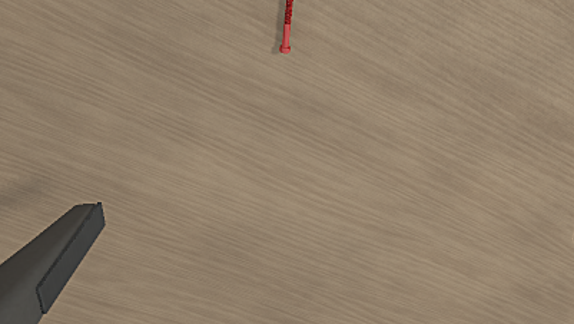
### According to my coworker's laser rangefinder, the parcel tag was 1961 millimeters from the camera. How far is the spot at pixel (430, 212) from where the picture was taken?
295 millimeters

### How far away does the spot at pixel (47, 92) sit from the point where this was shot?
251 millimeters

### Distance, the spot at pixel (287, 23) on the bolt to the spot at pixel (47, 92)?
105 millimeters

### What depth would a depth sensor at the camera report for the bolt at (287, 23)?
235 millimeters

